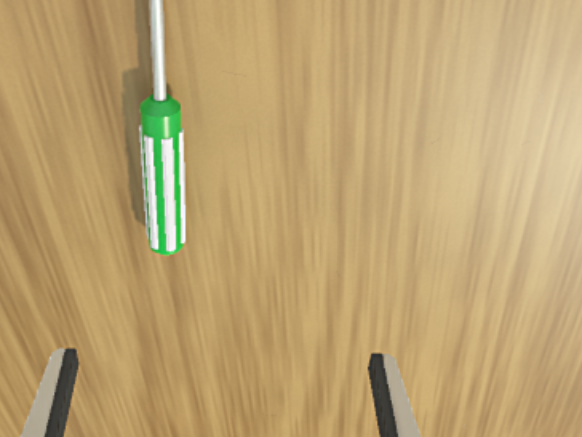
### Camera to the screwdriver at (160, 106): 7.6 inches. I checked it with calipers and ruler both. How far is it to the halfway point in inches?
That would be 3.8 inches.

